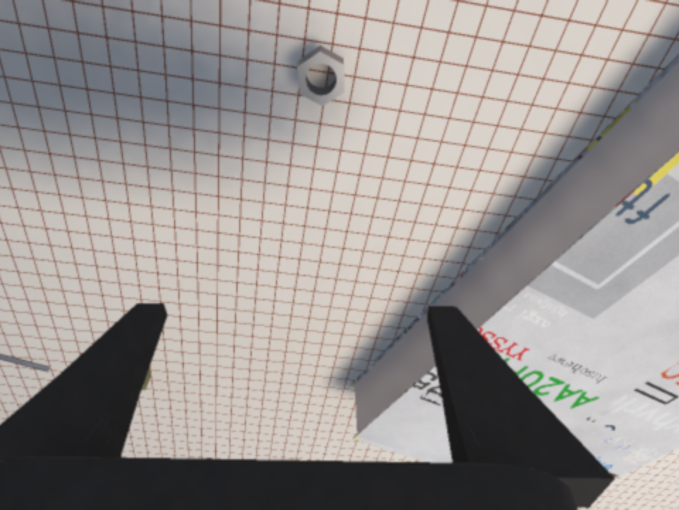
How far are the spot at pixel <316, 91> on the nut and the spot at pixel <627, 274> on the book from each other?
About 137 mm.
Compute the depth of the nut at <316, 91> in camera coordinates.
About 164 mm.
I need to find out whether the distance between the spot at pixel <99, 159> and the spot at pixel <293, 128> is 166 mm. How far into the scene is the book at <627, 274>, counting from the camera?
About 180 mm.
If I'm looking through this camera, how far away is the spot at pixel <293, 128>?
About 178 mm.
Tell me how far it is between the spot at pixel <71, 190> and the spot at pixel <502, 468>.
About 195 mm.
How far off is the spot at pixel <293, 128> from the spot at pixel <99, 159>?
About 81 mm.
